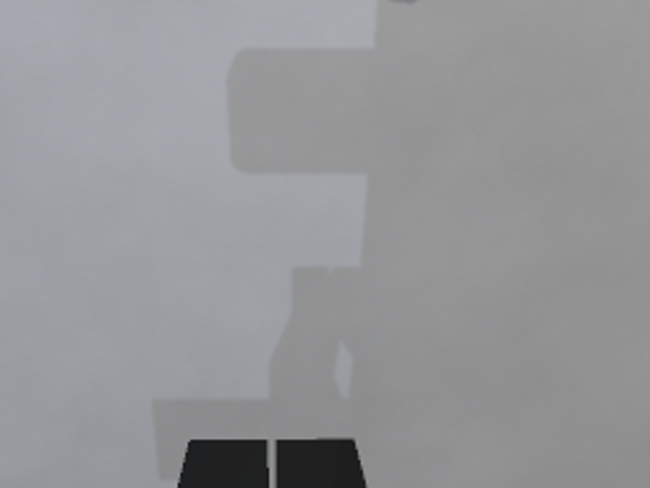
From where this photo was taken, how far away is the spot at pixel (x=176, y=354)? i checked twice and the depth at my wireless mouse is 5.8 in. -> approximately 12.3 in
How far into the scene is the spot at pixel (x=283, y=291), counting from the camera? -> approximately 11.8 in
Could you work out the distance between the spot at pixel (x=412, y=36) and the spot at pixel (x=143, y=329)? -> approximately 5.6 in
